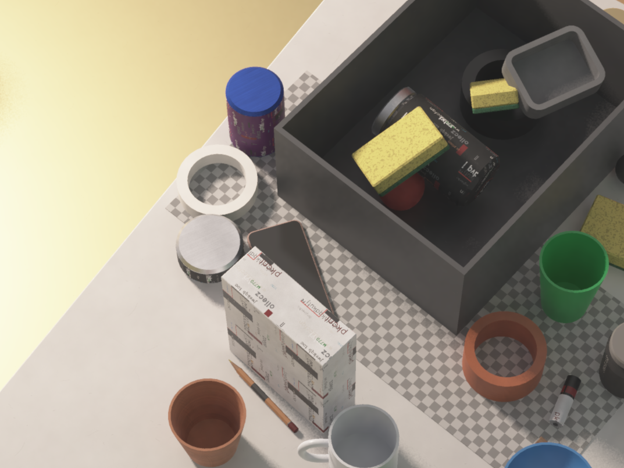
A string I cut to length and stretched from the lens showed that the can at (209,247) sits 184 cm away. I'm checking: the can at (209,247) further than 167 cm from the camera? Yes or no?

Yes

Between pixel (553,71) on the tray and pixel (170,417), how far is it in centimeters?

50

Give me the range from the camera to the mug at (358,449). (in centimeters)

177

